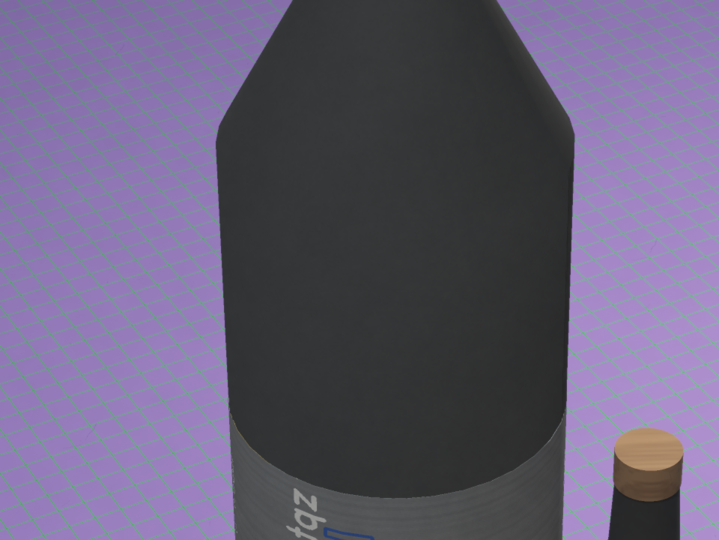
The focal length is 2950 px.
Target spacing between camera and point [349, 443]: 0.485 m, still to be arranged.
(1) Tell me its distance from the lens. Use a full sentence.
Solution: The z-distance from the camera to point [349, 443] is 0.722 m.
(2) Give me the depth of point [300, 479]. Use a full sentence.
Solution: Measured from the camera, point [300, 479] is 0.736 m away.
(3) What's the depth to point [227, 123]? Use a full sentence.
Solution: Point [227, 123] has a depth from the camera of 0.717 m.
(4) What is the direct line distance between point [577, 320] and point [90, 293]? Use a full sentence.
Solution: Measured point to point, point [577, 320] and point [90, 293] are 0.294 m apart.
